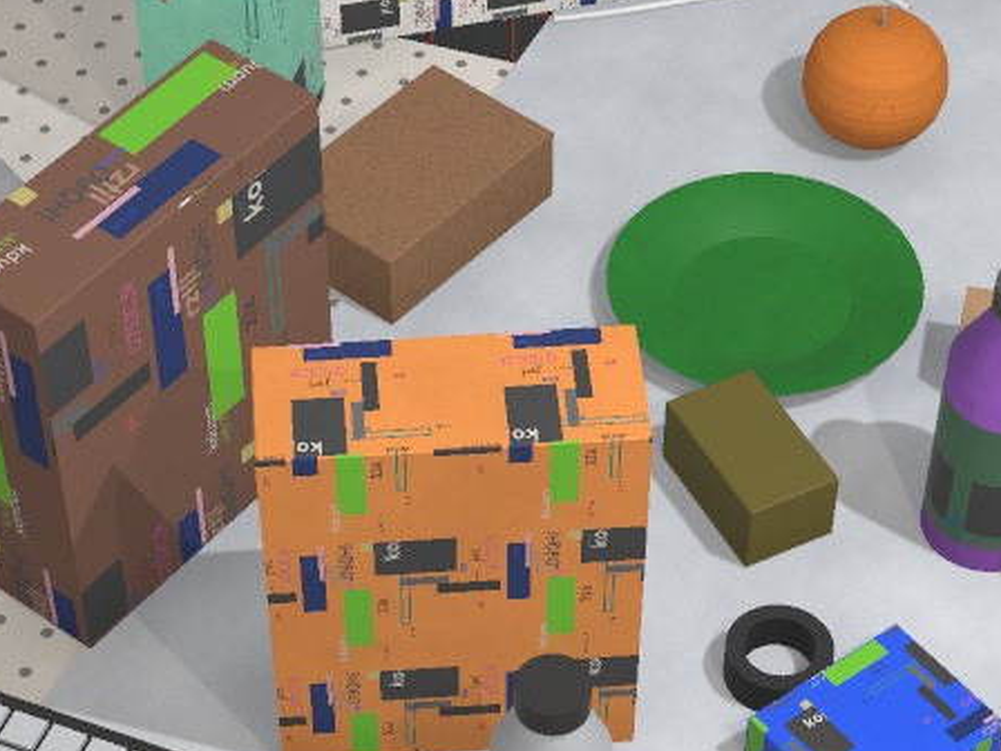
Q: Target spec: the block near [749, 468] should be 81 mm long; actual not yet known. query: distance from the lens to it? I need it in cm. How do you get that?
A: Actual span ≈ 8.7 cm
Endpoints: (693, 391), (806, 541)
Span in the image = √((806 − 693)² + (541 − 391)²) = 188 px
Focal length ≈ 2900 px
Distance = focal length × actual span ÷ span in the image = 2900 × 8.7 ÷ 188 = 134.2 cm
